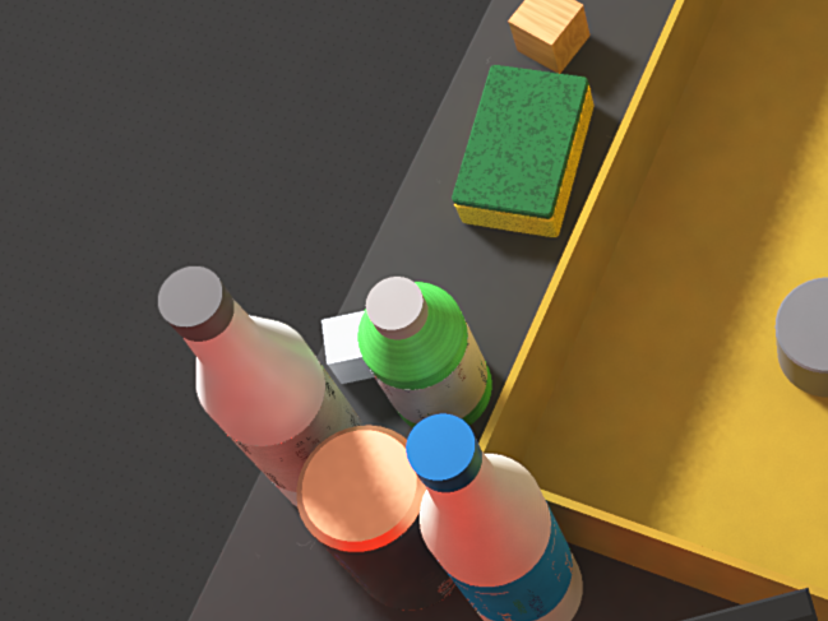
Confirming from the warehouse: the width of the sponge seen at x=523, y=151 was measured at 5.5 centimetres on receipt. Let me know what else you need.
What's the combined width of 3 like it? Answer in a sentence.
Going by the figure you gave, it's 16.5 centimetres.
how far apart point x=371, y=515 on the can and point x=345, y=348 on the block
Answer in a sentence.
I get 13.8 centimetres.
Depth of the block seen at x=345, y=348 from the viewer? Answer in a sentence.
It's 81.5 centimetres away.
